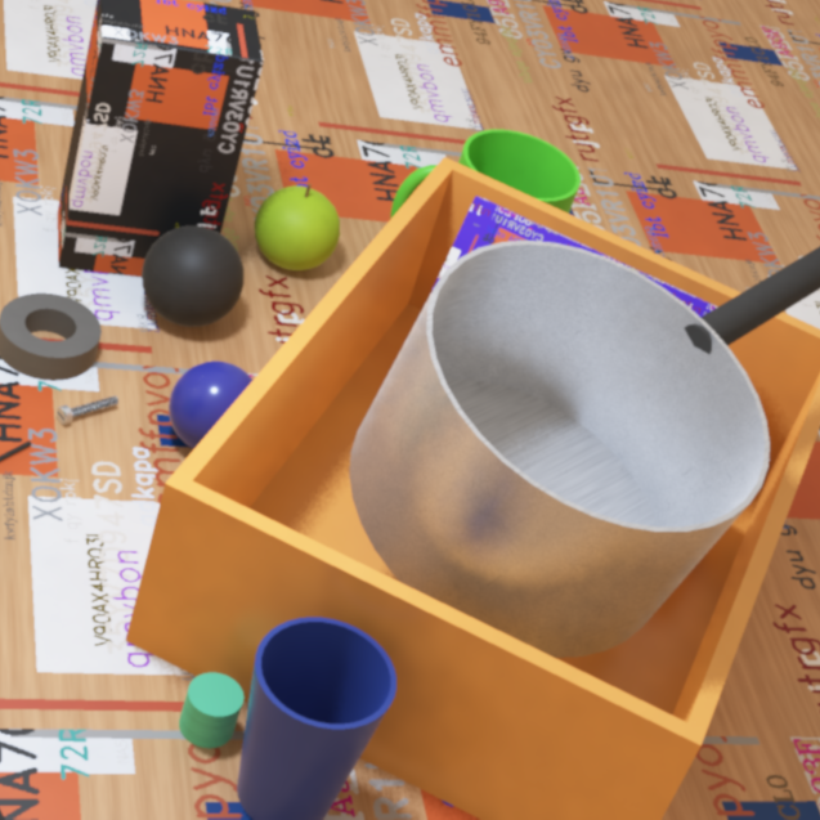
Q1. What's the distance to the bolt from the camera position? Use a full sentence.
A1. The distance from the camera to the bolt is 116.3 cm.

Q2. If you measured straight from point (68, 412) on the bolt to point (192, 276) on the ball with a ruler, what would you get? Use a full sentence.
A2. The Euclidean distance from point (68, 412) on the bolt to point (192, 276) on the ball measures 12.6 cm.

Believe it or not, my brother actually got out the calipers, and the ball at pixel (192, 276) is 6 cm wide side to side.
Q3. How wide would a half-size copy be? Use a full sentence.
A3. That would be 3 cm.

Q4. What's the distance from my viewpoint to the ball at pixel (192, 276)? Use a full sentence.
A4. The ball at pixel (192, 276) is at a depth of 114.4 cm.

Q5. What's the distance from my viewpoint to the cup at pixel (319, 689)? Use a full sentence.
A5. In camera coordinates, the cup at pixel (319, 689) has a depth of 92.3 cm.

